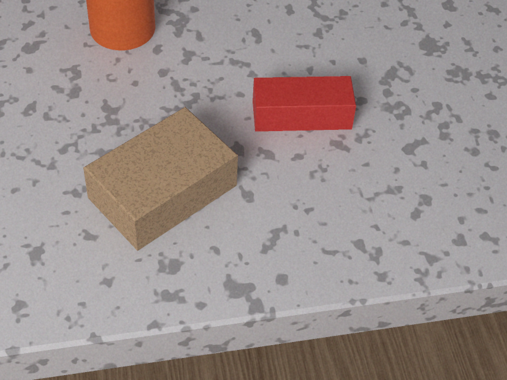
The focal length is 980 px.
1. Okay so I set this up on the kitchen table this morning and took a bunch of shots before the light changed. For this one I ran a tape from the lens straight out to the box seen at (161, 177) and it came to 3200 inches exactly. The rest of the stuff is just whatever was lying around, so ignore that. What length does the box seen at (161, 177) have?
Approximately 2.7 inches.
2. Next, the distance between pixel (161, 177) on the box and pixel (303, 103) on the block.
Approximately 3.6 inches.
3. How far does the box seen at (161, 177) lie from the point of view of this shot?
Roughly 18.8 inches. The 3200 inches figure must have the wrong number or unit.
